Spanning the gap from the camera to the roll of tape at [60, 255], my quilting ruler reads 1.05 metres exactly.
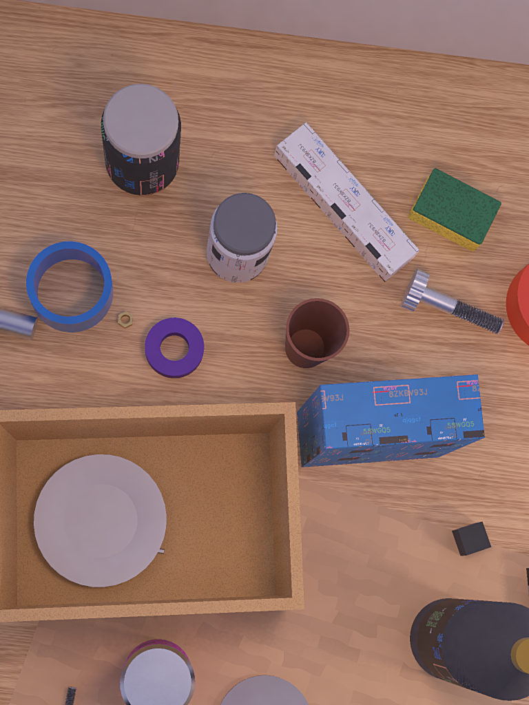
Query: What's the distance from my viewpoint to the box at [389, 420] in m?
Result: The depth is 0.91 metres.
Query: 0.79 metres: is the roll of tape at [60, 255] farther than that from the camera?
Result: Yes
